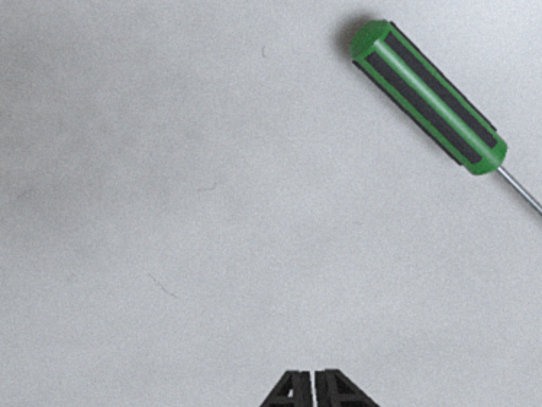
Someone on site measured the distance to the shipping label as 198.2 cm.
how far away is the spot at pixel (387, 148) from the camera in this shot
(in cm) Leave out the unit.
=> 26.6
